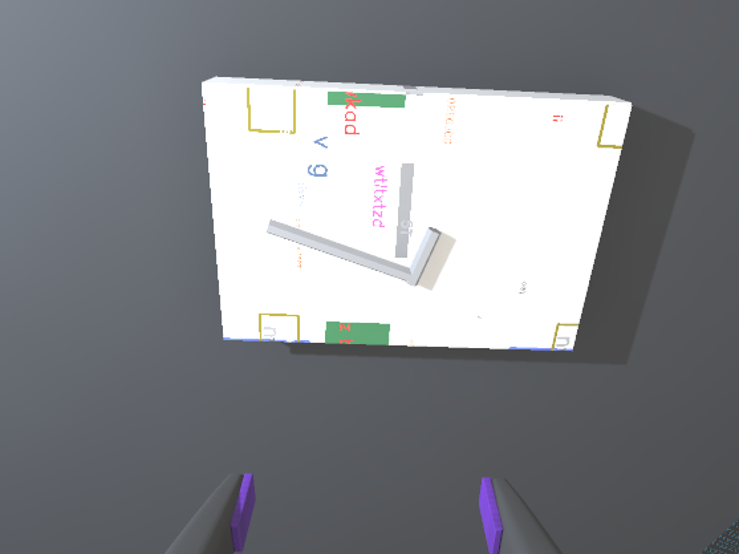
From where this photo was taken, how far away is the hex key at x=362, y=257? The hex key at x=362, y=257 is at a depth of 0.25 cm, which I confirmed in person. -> About 0.25 metres, going by the photo. Is 0.25 cm a typo?
